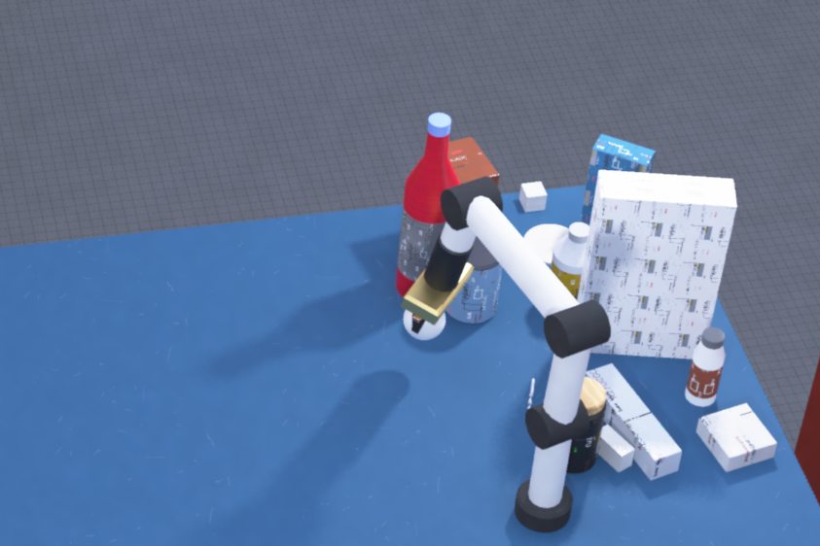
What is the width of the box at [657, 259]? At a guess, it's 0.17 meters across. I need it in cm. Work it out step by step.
Distance from the camera ~ 328.0 cm
Edge pixels: (586, 253), (721, 275)
Span in the image = sqrt((721 - 586)**2 + (275 - 253)**2) = 137 px
Focal length ~ 2440 px
Actual span = distance from the camera * span in the image / focal length = 328.0 * 137 / 2440 = 18.4 cm
